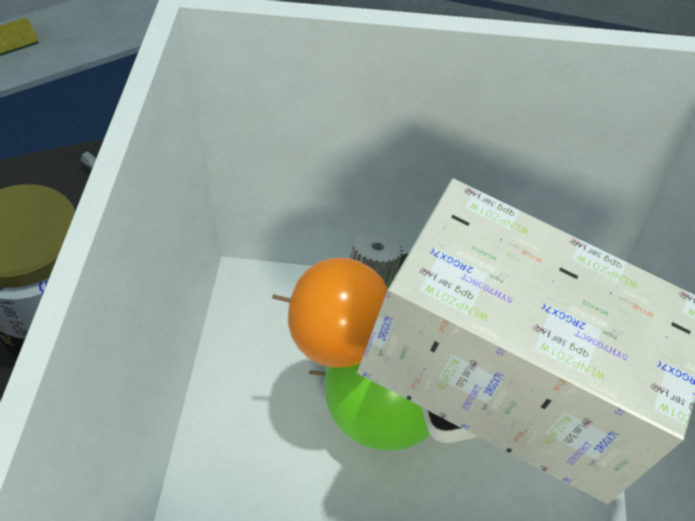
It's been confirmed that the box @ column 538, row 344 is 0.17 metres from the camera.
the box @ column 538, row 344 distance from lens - 0.17 metres.
